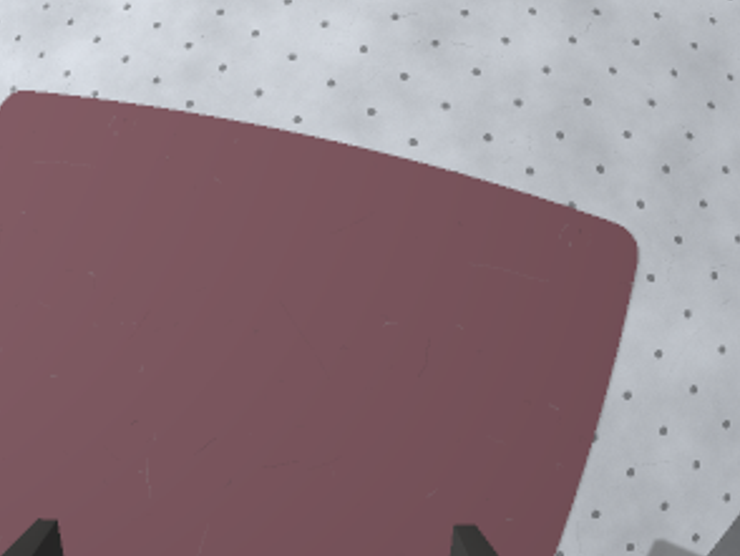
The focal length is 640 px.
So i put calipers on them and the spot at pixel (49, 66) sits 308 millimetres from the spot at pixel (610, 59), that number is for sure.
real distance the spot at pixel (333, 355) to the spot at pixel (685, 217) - 190 millimetres
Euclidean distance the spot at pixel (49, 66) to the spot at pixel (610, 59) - 308 millimetres
